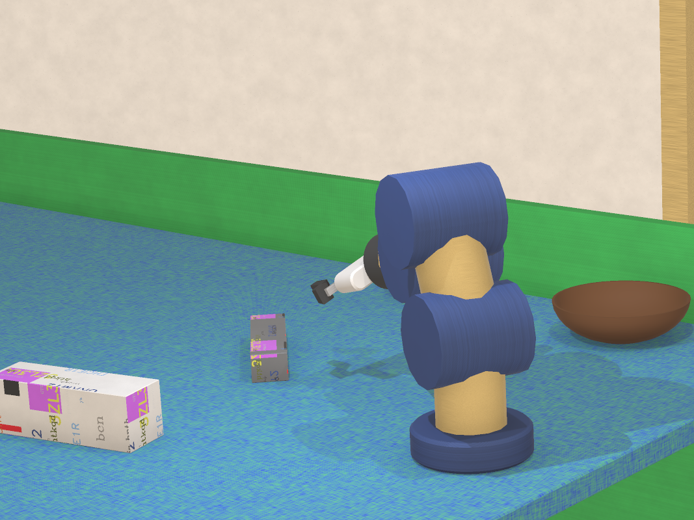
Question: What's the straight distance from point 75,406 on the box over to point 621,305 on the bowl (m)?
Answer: 0.78 m

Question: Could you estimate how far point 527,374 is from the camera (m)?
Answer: 2.41 m

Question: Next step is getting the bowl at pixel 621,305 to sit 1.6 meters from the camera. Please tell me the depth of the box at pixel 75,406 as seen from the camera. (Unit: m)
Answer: 2.23 m

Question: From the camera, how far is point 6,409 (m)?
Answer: 2.29 m

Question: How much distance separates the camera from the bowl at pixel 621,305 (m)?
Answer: 2.61 m

